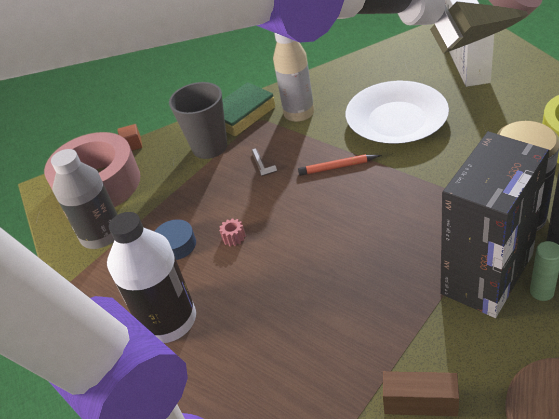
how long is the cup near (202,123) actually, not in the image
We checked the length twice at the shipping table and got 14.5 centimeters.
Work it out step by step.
Real span ≈ 14.5 cm (as stated)
There's nothing to calculate: the length is 14.5 cm.
